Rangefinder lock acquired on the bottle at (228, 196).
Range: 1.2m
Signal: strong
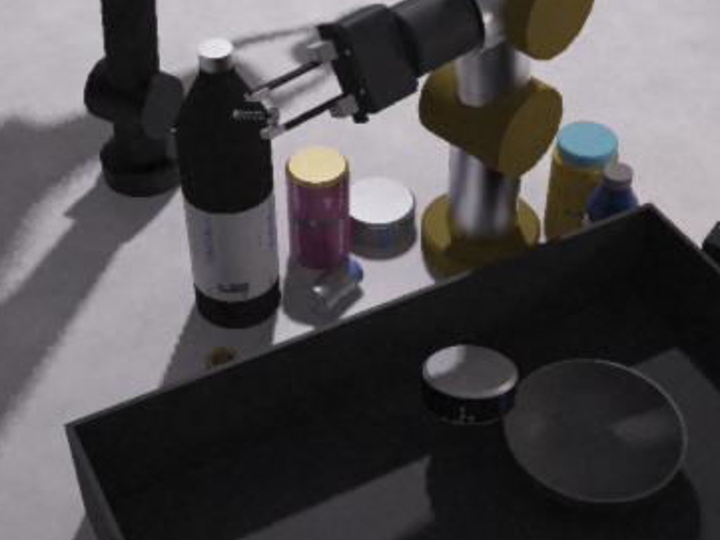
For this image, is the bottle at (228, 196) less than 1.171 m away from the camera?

nope

